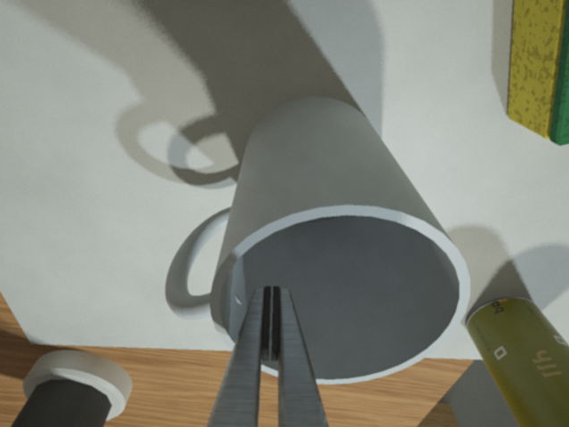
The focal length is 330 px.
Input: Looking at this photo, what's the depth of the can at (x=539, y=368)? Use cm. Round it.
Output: 21
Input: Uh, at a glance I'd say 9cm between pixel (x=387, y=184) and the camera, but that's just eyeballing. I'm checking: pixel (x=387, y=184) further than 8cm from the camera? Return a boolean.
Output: true
